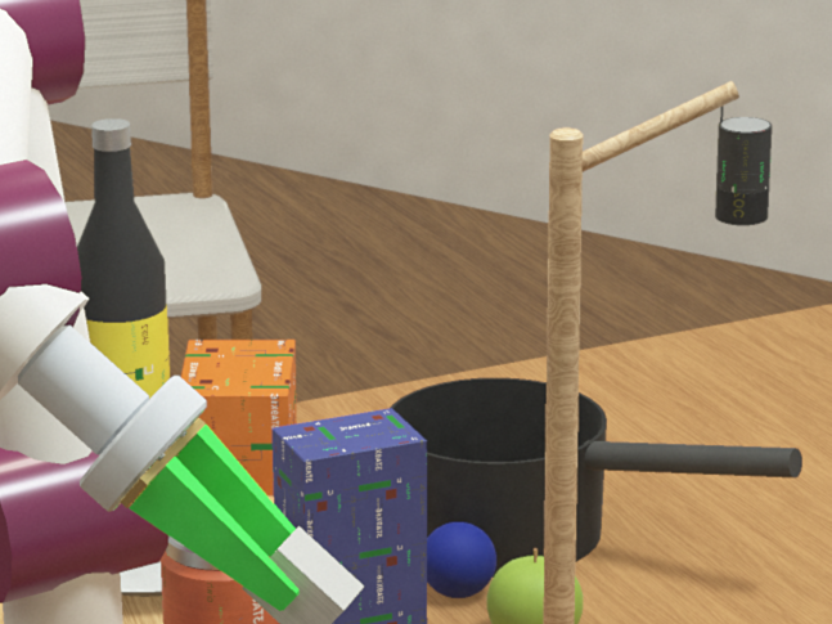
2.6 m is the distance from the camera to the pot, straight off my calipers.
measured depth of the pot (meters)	2.6
